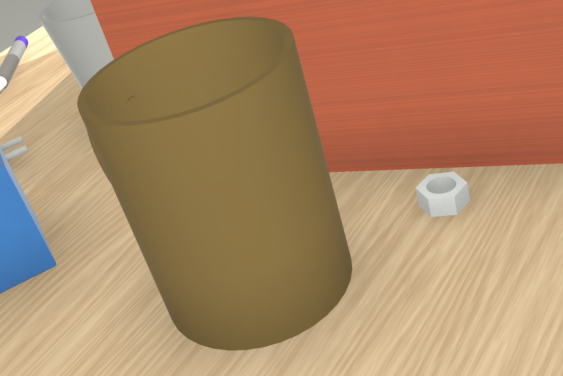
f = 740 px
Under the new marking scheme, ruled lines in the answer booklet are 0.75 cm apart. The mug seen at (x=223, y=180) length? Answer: 13.3 cm
